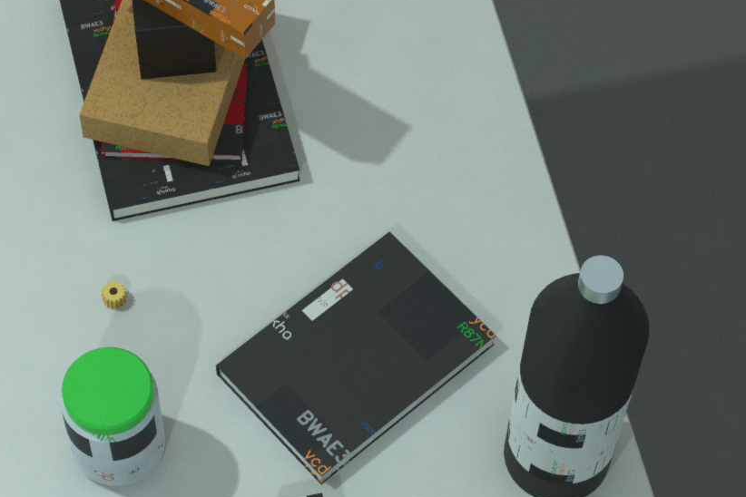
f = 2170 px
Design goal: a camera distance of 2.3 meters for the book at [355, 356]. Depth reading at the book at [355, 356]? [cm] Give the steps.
True size: about 13.6 cm
Edges: (307, 294), (405, 416)
Size in pixels = sqrt((405 - 307)^2 + (416 - 294)^2) = 156 px
Distance = focal length * true size / size in pixels = 2170 * 13.6 / 156 = 189.2 cm
